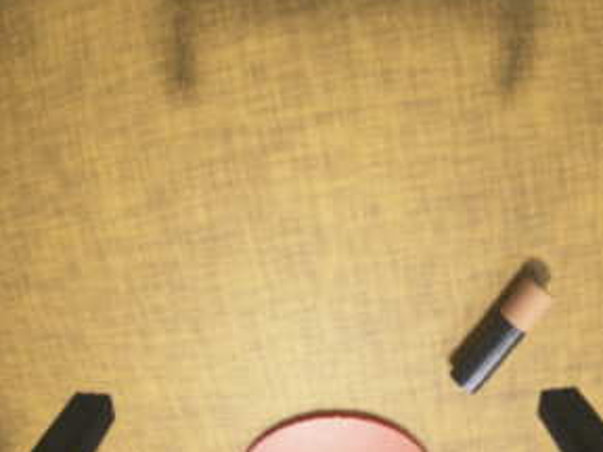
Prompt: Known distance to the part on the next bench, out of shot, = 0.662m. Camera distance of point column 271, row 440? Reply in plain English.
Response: The camera is separated from point column 271, row 440 by 0.221m.

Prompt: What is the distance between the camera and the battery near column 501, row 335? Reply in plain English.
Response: In camera coordinates, the battery near column 501, row 335 has a depth of 0.195m.

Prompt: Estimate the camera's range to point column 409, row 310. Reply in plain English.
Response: Along the camera's viewing axis, point column 409, row 310 is 0.208m out.

